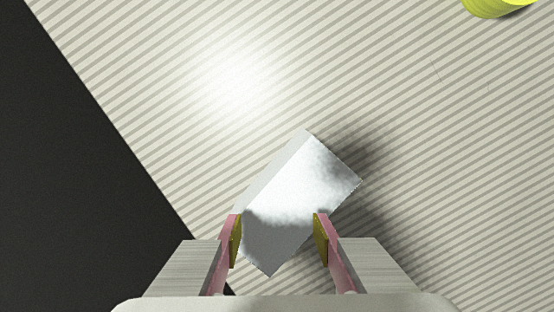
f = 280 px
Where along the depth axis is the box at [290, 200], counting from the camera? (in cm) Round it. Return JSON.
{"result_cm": 18}
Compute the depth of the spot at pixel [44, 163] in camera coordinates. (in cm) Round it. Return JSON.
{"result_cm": 36}
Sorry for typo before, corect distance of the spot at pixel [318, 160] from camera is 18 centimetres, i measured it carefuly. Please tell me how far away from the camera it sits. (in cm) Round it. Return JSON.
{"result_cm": 18}
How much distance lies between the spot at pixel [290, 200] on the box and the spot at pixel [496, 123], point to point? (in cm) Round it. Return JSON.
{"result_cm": 22}
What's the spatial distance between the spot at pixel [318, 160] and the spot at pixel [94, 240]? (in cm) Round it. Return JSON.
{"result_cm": 35}
